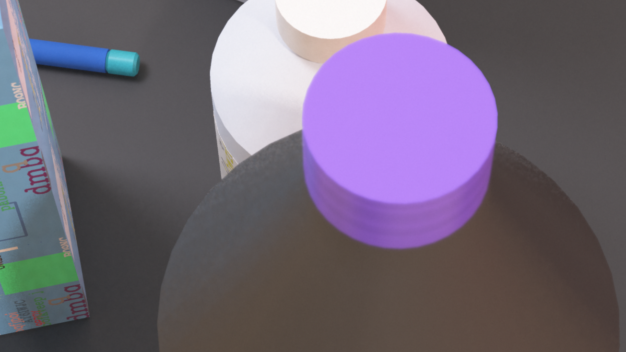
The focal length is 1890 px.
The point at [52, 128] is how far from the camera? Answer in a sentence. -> The point at [52, 128] sits about 60.8 cm away.
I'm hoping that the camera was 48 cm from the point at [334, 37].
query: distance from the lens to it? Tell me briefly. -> Somewhere near 49.5 cm.
